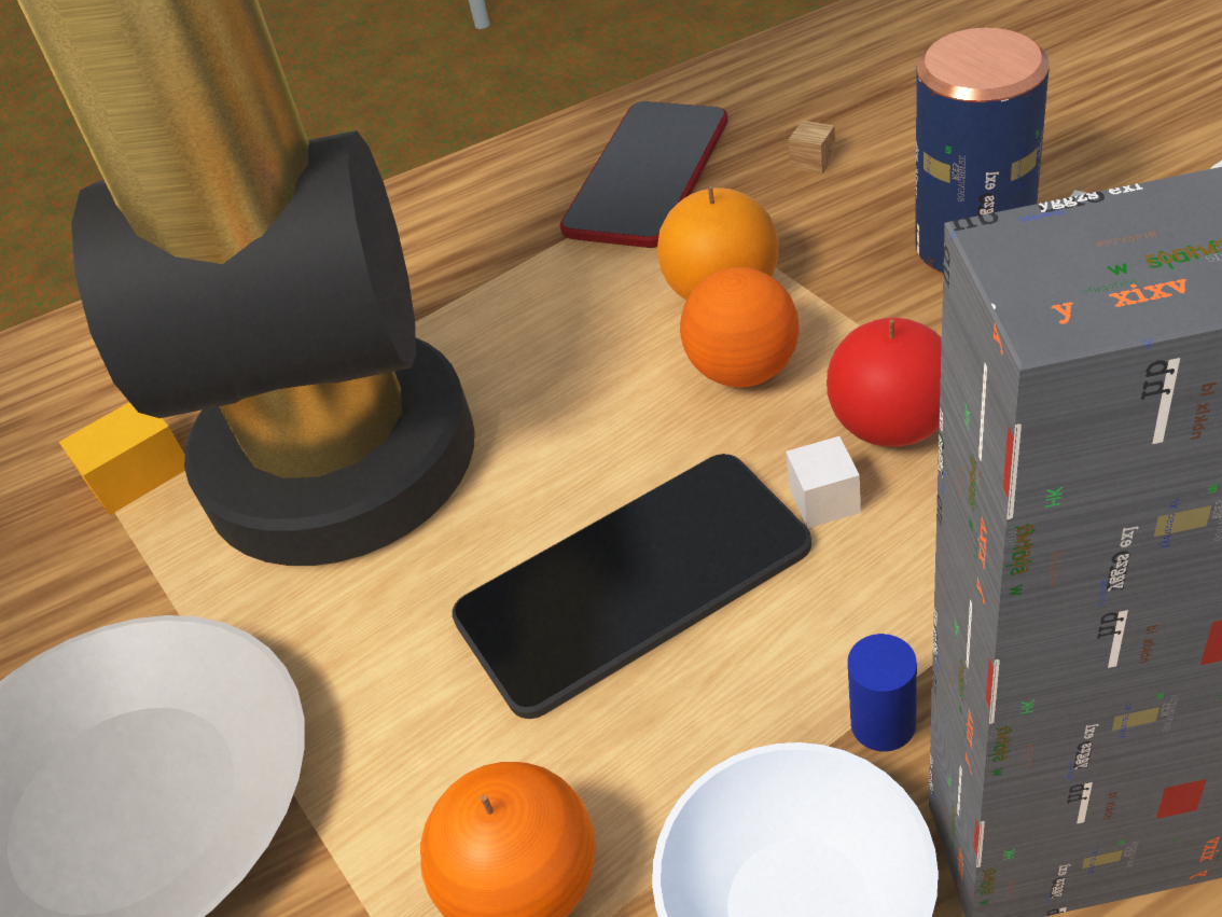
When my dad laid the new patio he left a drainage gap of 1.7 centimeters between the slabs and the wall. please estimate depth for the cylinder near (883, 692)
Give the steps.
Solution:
Actual span ≈ 2.6 cm
Edges: (849, 692), (916, 692)
Span in the image = 916 − 849 = 67 px
Focal length ≈ 1320 px
Distance = focal length × actual span ÷ span in the image = 1320 × 2.6 ÷ 67 = 51.2 cm
